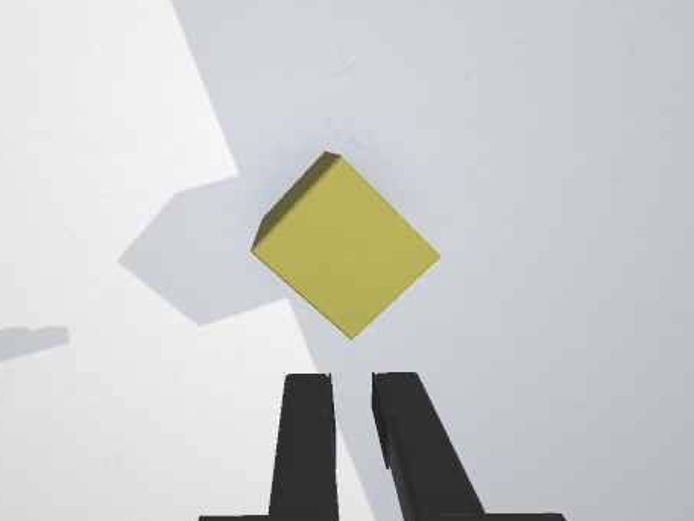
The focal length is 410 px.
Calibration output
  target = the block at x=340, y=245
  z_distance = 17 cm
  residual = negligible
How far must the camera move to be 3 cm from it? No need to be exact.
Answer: That comes to 14 cm.
